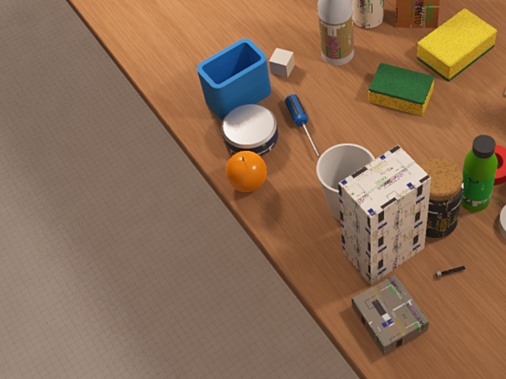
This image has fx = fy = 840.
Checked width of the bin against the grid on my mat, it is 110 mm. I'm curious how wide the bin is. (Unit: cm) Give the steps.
Real size ~ 11.0 cm (from the question)
So the width is 11.0 cm.
